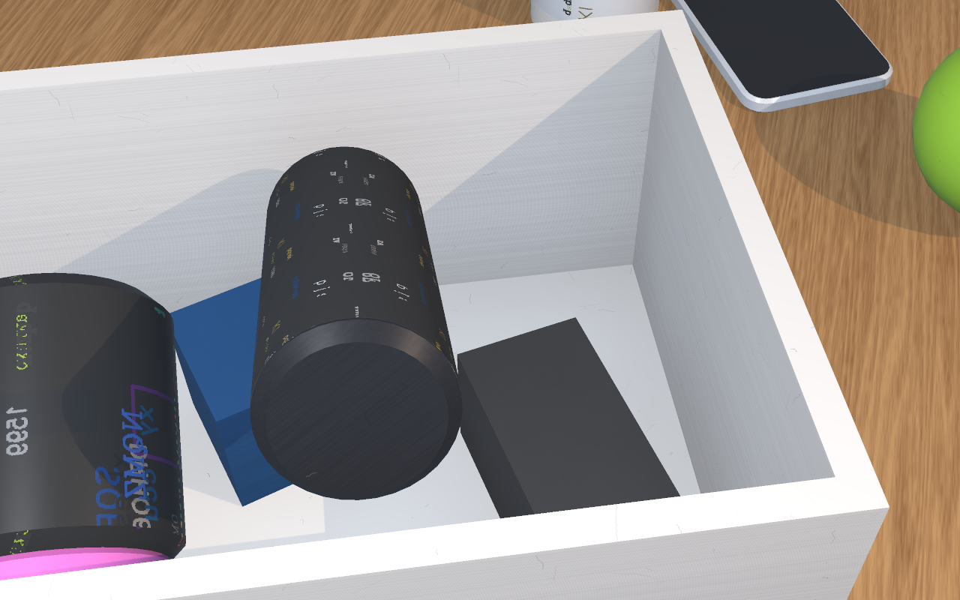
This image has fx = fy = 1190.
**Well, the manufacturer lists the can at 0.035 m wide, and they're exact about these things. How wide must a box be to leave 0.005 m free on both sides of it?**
0.045 m.

